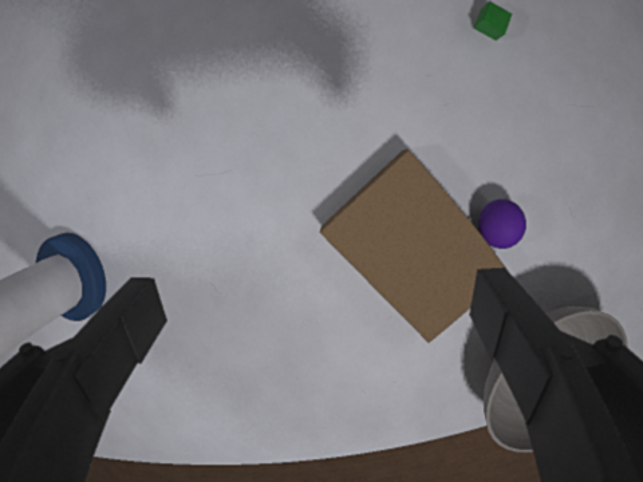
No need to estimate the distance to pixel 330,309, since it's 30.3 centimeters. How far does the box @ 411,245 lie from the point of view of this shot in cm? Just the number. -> 25.8
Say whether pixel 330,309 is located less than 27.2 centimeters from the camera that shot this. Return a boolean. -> False
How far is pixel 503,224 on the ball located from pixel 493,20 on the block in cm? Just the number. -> 16
